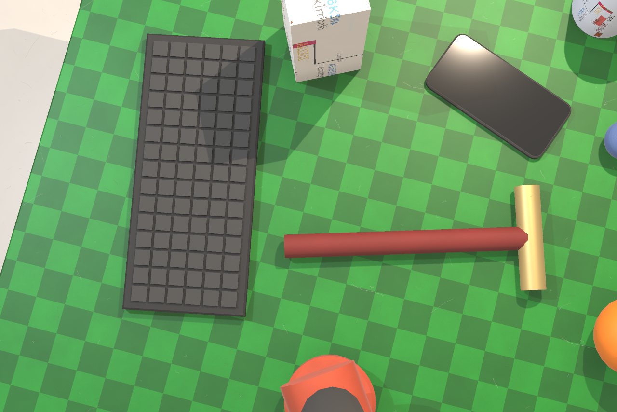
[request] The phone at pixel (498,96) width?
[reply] 0.073 m.
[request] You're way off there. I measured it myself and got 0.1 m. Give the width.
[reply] 0.1 m.
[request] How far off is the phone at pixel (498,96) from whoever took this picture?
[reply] 1.268 m.
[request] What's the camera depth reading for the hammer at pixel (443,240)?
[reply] 1.22 m.
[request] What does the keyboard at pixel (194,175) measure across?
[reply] 0.177 m.
